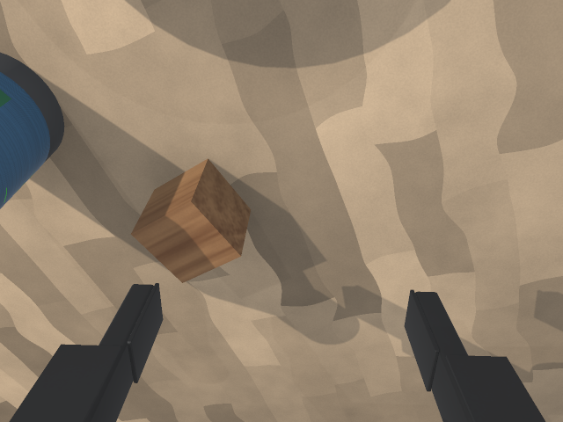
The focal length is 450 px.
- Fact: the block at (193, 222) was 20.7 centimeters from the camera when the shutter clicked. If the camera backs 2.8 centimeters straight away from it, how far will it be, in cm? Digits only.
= 23.5
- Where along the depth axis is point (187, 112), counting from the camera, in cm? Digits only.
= 21.5
